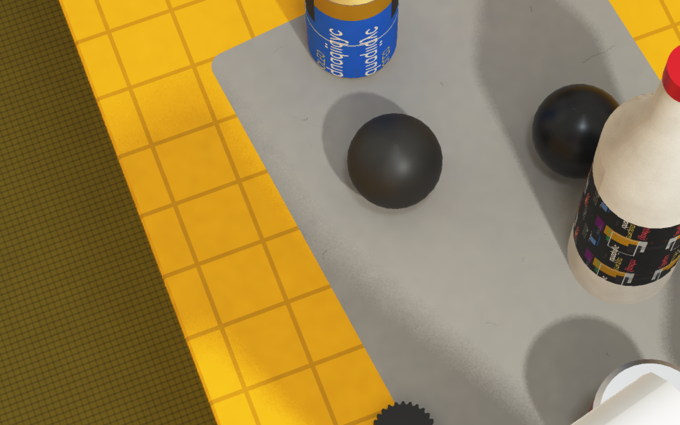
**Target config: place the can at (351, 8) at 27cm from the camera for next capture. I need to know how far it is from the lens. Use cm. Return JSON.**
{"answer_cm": 123}

